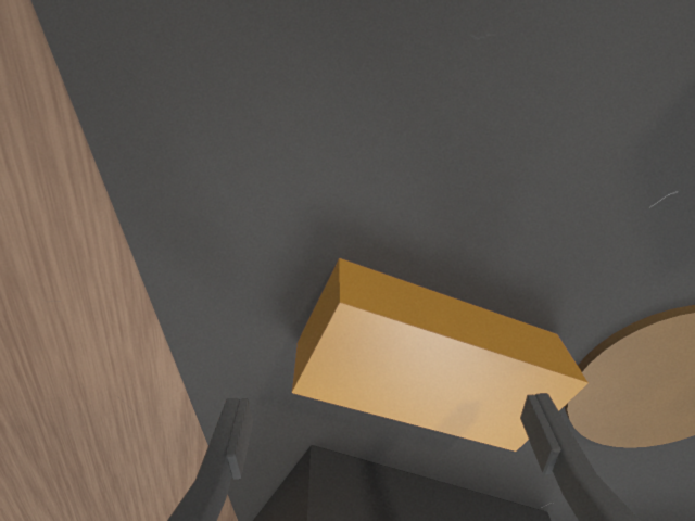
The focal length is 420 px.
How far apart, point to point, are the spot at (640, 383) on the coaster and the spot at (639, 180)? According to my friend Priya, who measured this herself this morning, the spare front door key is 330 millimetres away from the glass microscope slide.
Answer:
Around 96 millimetres
